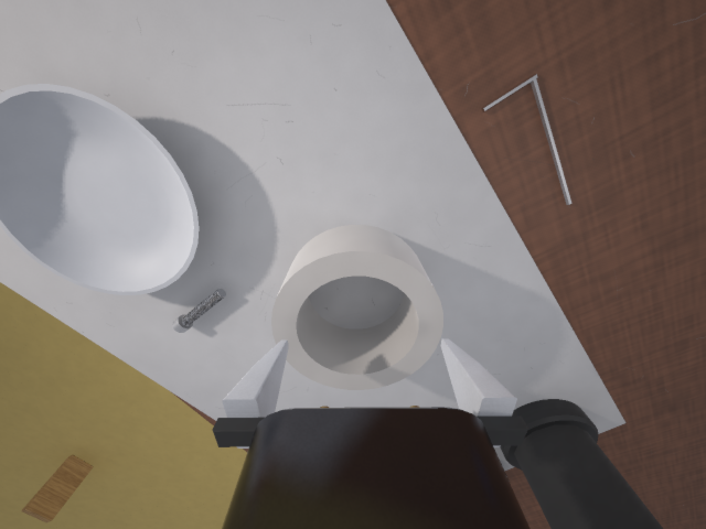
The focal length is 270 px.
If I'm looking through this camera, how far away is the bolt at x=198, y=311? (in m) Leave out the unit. 0.21
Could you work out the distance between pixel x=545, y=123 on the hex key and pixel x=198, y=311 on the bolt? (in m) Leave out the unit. 0.266
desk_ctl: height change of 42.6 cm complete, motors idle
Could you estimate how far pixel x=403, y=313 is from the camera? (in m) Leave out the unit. 0.209
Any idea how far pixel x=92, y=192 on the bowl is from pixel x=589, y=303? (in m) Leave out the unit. 0.37
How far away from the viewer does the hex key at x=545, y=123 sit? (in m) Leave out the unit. 0.164
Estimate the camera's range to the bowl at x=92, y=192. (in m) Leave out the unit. 0.177
